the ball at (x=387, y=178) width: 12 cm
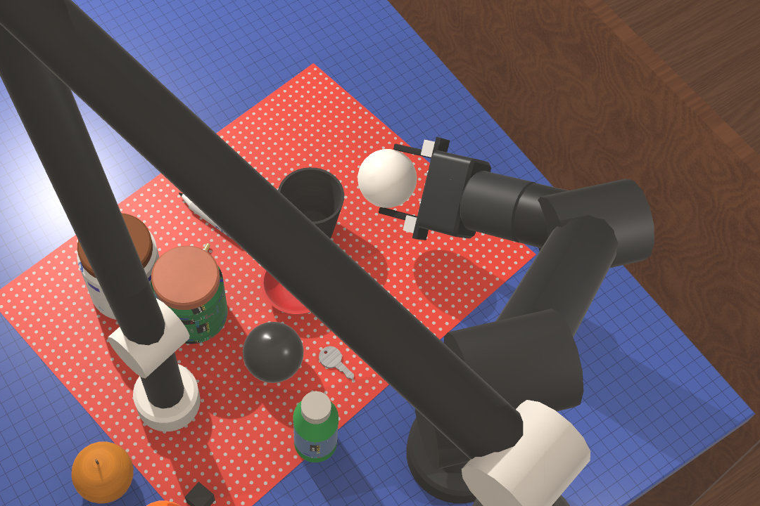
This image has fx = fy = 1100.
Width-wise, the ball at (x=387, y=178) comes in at 12 cm.
